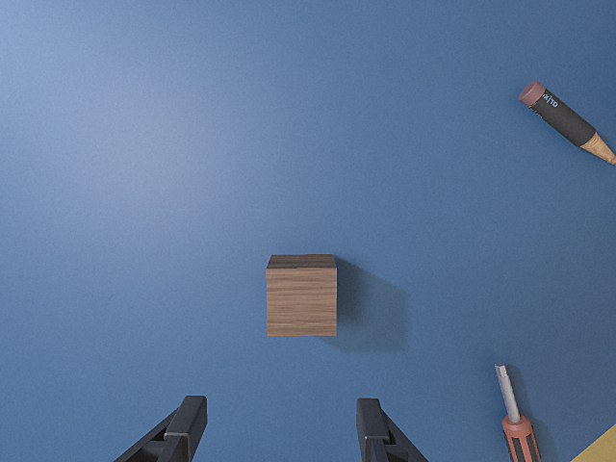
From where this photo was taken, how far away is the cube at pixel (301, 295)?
The cube at pixel (301, 295) sits 32.2 centimeters from the camera.

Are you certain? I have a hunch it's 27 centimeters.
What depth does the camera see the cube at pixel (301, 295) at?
Seen from the camera, the cube at pixel (301, 295) lies at a depth of 32.2 centimeters.

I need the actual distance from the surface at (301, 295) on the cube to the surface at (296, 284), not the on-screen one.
Taking depth into account, the surface at (301, 295) on the cube and the surface at (296, 284) are 0.9 centimeters apart.

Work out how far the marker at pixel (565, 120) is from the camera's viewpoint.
Relative to the camera, the marker at pixel (565, 120) sits at a depth of 33.8 centimeters.

